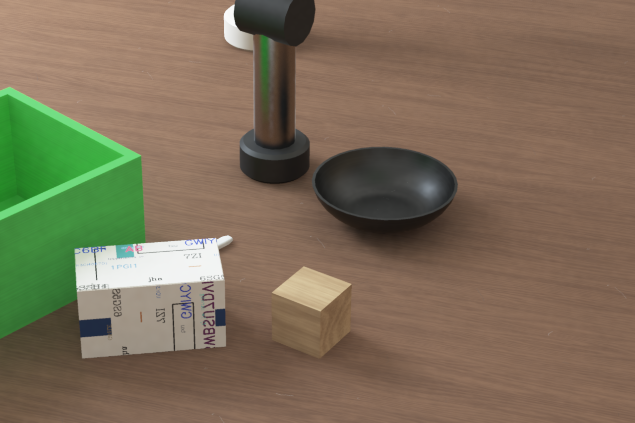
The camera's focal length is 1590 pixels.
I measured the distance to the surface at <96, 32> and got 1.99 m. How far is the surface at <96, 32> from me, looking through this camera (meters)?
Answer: 1.99 m.
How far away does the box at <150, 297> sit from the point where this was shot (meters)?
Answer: 1.38 m.
